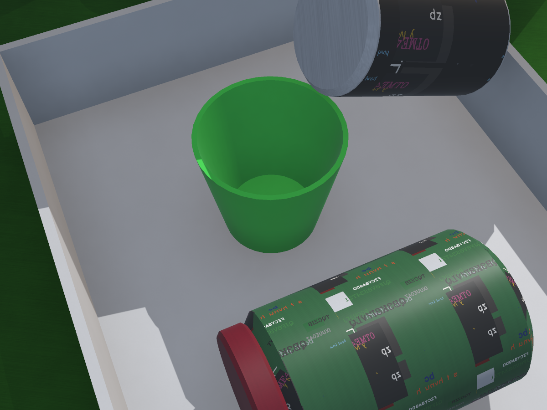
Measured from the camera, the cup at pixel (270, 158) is 44.6 centimeters away.
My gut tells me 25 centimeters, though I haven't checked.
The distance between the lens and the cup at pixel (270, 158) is 44.6 centimeters.
